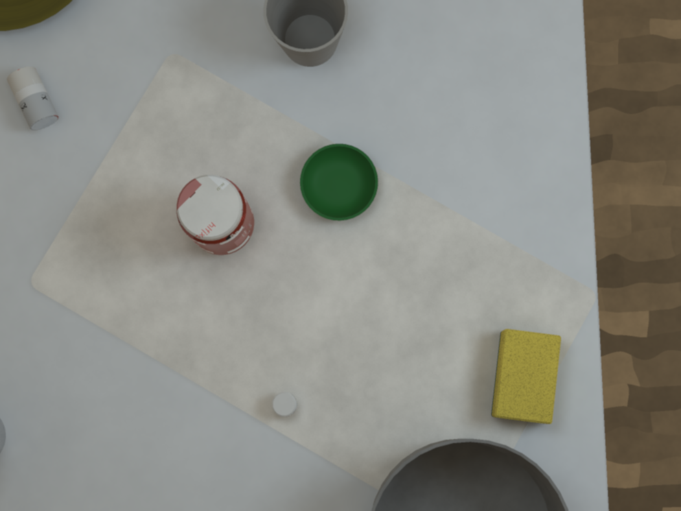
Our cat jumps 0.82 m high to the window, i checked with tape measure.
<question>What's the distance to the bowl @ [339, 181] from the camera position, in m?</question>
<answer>About 1.31 m</answer>
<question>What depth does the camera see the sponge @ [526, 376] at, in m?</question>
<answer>About 1.25 m</answer>
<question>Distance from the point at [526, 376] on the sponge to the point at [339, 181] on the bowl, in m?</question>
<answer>About 0.29 m</answer>
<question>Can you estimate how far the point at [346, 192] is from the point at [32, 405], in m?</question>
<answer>About 0.41 m</answer>
